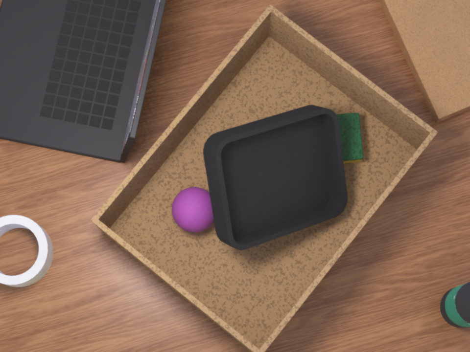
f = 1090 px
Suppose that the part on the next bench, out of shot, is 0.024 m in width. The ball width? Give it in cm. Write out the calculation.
Depth ≈ 156.7 cm
Edges: (172, 213), (211, 206)
Apparent size = sqrt((211 - 172)^2 + (213 - 206)^2) = 40 px
True size = depth * apparent size / focal length = 156.7 * 40 / 1090 = 5.8 cm
